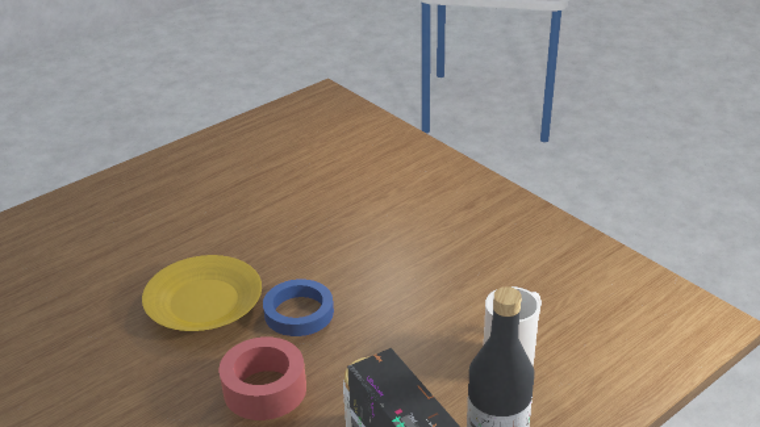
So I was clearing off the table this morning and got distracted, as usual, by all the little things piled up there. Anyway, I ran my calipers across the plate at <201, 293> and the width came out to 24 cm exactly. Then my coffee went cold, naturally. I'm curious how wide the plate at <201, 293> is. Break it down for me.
Real size ≈ 24.0 cm, as given
So the width is 24.0 cm.
